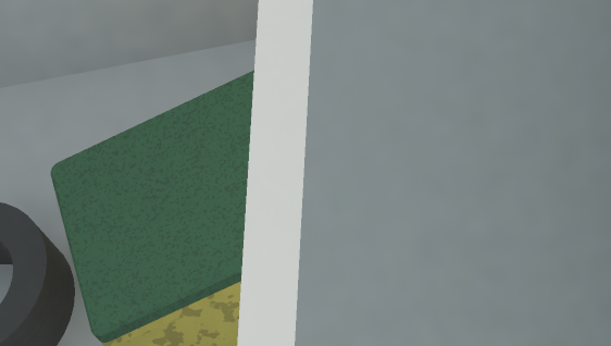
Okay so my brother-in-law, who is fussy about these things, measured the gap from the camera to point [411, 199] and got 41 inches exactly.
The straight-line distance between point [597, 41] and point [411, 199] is 8 inches.
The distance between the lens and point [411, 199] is 41 inches.
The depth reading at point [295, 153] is 38 inches.
